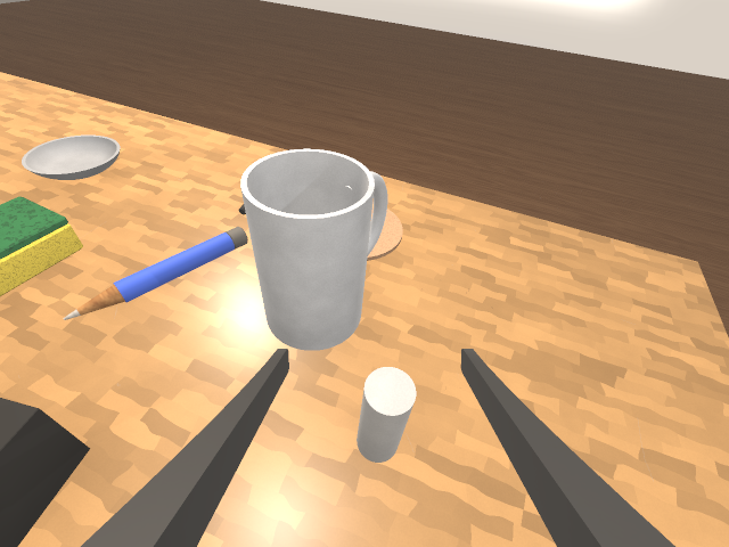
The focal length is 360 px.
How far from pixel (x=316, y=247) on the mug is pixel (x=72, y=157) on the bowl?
Roughly 373 mm.
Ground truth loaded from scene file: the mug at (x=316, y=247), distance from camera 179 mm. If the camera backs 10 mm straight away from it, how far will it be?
189 mm.
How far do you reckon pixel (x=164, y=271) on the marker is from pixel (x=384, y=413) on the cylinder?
Roughly 201 mm.
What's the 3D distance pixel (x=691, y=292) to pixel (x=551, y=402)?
Roughly 195 mm.
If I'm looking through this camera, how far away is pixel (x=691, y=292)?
Roughly 311 mm.
